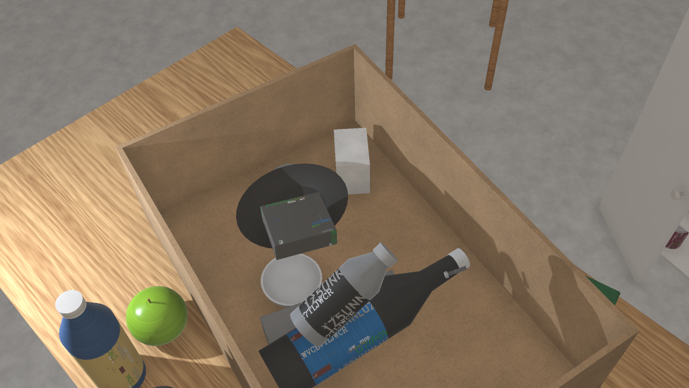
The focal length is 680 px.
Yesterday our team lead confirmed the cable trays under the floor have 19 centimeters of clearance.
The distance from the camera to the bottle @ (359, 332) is 84.8 centimeters.
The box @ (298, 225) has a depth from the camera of 89.7 centimeters.
